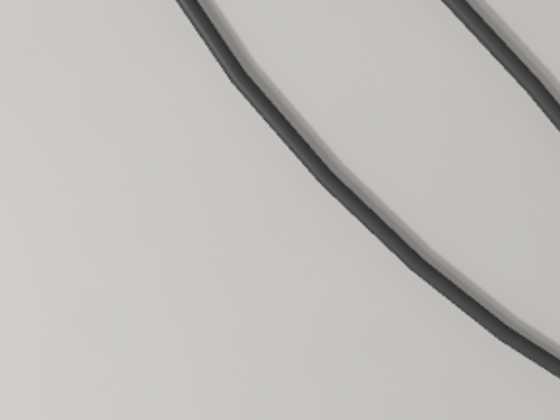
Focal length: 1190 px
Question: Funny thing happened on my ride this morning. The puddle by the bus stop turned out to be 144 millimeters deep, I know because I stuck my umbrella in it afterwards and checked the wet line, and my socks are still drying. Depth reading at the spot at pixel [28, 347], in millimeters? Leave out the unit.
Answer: 299

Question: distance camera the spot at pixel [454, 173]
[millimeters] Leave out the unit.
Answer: 280

